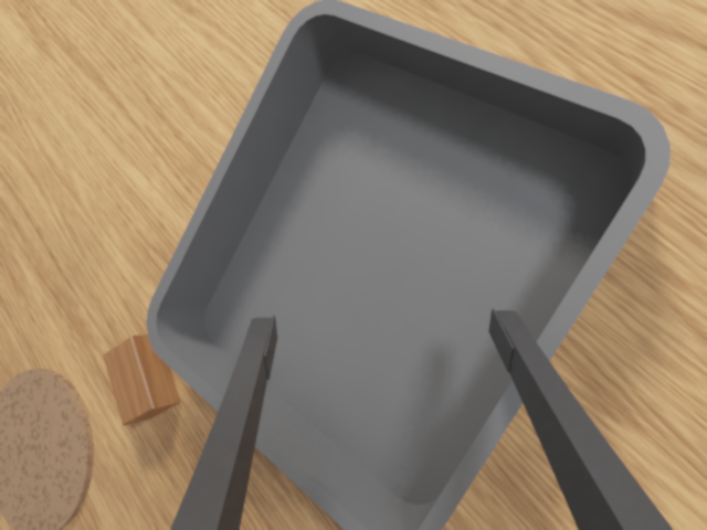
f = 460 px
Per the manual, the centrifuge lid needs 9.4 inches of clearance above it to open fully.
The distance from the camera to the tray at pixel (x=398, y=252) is 7.6 inches.
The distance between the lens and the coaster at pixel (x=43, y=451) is 10.7 inches.
